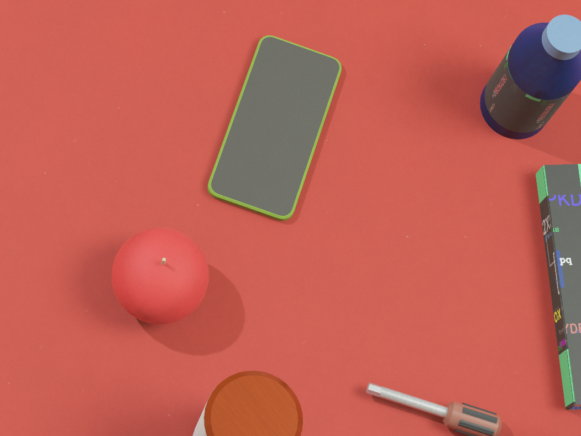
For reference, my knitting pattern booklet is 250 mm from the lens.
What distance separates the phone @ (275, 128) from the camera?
approx. 1251 mm

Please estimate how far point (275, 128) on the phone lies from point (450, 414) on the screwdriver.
approx. 258 mm

